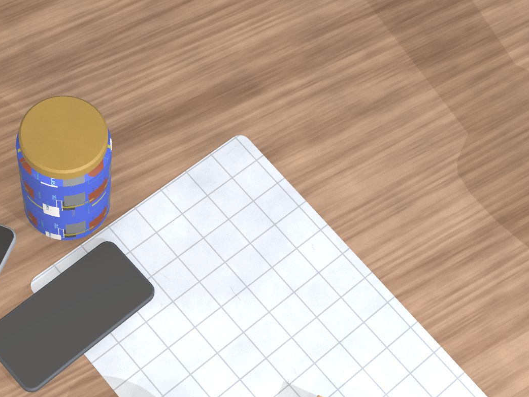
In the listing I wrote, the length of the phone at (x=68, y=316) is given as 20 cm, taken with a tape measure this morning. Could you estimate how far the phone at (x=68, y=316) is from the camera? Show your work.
True span ≈ 20.0 cm (given)
Endpoints: (4, 366), (132, 264)
Span in the image = √((132 − 4)² + (366 − 264)²) = 164 px
Focal length ≈ 1120 px
Distance from the camera = focal length × true span ÷ span in the image = 1120 × 20.0 ÷ 164 = 136.6 cm
